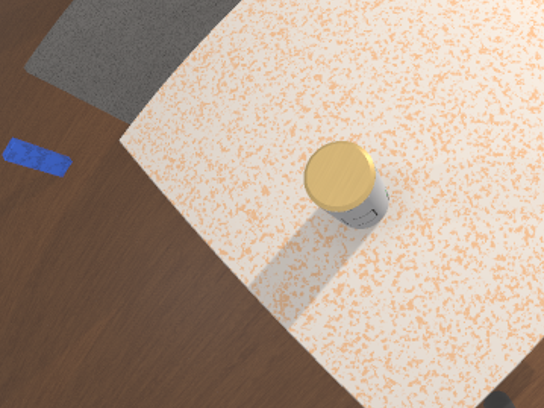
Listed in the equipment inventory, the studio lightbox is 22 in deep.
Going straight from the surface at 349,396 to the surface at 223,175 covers 41.2 in.
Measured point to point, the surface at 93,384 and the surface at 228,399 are 27.8 in apart.
